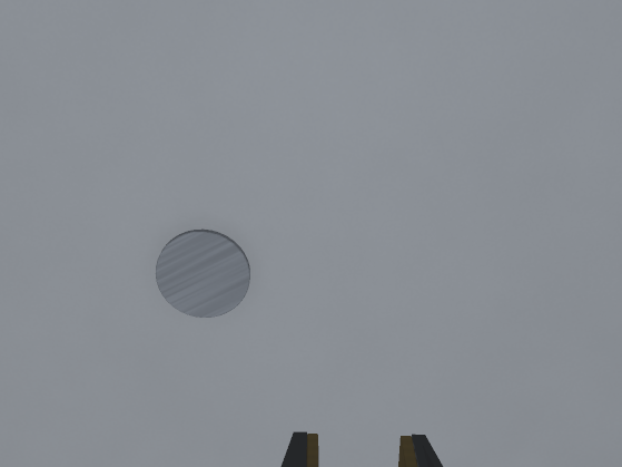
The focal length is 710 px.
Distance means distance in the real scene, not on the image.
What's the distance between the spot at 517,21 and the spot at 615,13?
22 mm.

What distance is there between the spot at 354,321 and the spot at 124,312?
60 mm.

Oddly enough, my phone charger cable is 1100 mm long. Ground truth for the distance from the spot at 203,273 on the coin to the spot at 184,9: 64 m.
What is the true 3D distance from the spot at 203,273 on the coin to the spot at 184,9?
It looks closer to 64 mm, so I'd double-check that 64 m.

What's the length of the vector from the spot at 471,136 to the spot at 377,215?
29 mm.

